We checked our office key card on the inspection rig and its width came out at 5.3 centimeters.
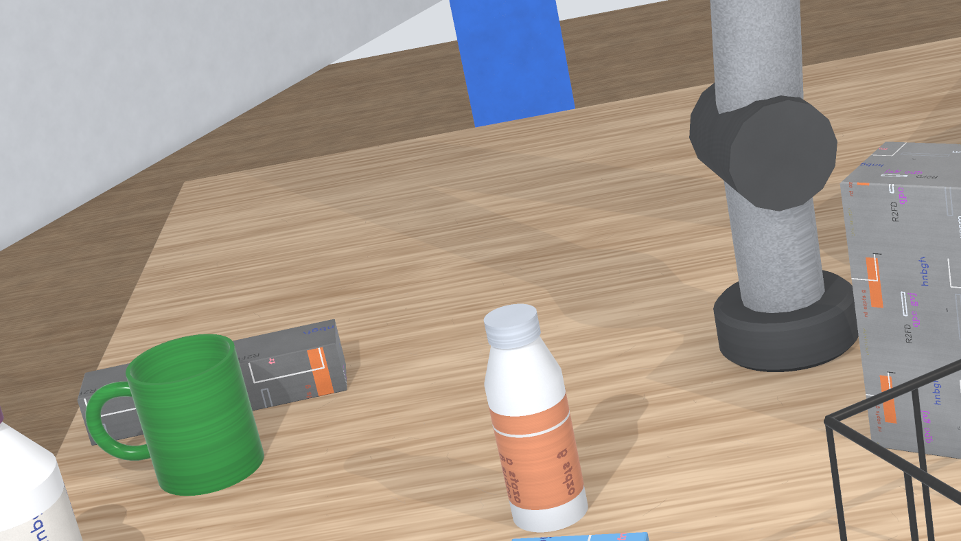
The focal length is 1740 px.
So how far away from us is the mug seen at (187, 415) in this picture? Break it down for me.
Real span: about 10.8 cm
Edges: (96, 442), (249, 400)
Span in the image = sqrt((249 - 96)^2 + (442 - 400)^2) = 159 px
Distance = focal length * real span / span in the image = 1740 * 10.8 / 159 = 118.2 cm
